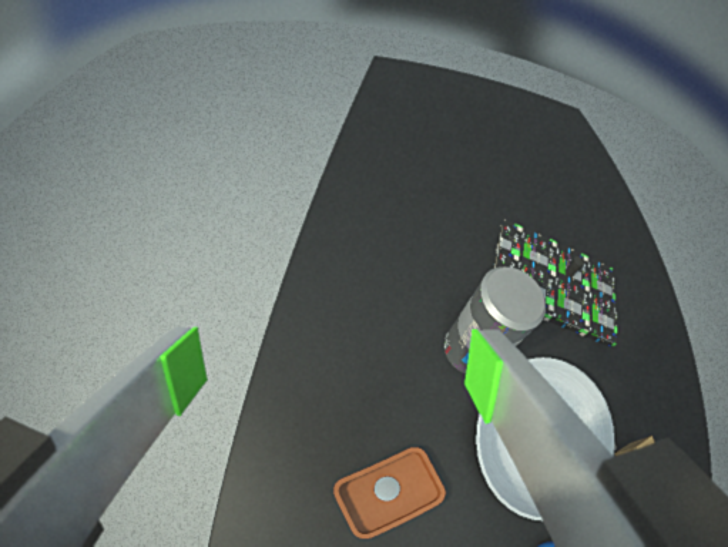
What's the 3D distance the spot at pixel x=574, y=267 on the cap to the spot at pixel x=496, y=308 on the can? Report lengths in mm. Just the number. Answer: 244
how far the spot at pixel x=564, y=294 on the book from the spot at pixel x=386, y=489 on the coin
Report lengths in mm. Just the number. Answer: 342
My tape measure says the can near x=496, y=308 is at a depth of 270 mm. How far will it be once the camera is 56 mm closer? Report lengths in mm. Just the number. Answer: 214
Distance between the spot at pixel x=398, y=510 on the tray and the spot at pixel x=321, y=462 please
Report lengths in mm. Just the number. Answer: 89
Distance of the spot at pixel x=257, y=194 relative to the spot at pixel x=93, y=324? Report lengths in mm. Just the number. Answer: 953
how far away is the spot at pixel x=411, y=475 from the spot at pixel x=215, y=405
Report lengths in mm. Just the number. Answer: 904
